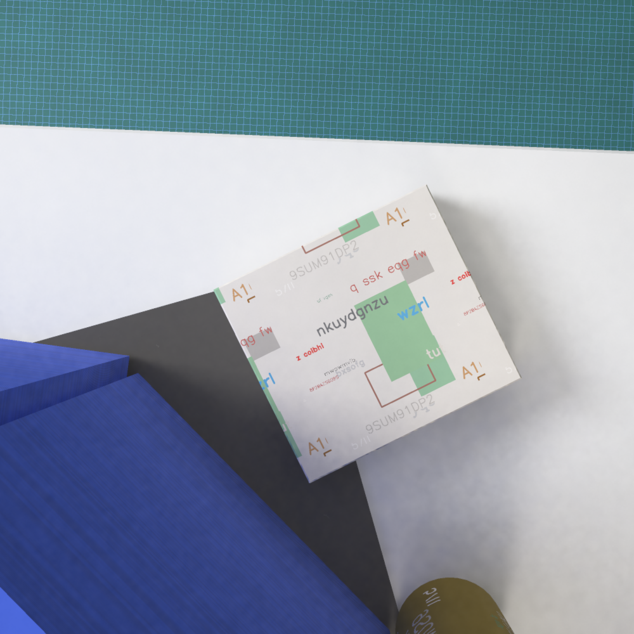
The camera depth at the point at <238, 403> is 18.3 inches.
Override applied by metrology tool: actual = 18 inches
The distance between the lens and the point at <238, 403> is 18 inches.
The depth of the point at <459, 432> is 18.1 inches.
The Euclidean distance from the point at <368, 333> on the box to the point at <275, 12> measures 38.6 inches.
